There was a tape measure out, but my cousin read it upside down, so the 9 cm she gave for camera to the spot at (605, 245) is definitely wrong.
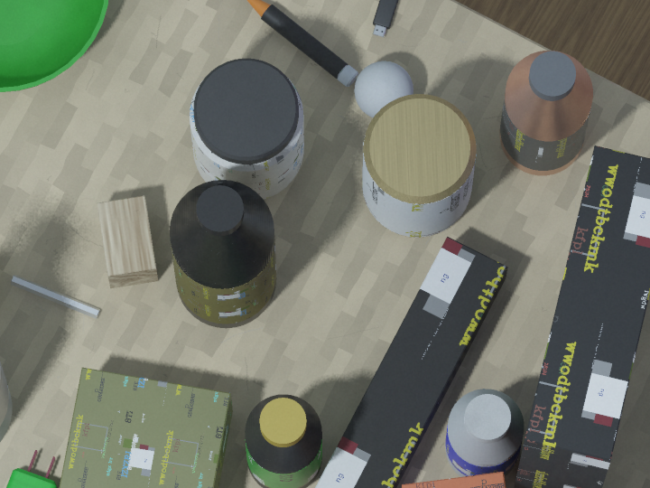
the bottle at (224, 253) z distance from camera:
324 cm
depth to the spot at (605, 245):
311 cm
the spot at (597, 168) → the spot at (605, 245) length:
5 cm
